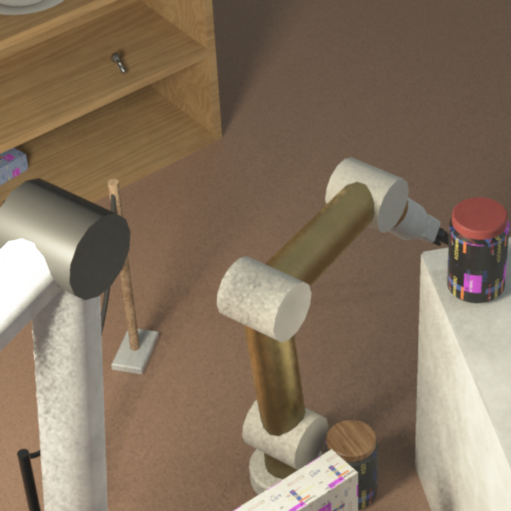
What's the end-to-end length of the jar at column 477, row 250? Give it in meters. 0.14m
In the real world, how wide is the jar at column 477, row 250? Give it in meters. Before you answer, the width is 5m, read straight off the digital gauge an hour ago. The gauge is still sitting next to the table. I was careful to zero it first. About 0.08m, going by the photo. Is 5m a typo?
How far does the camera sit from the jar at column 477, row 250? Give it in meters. 2.17m
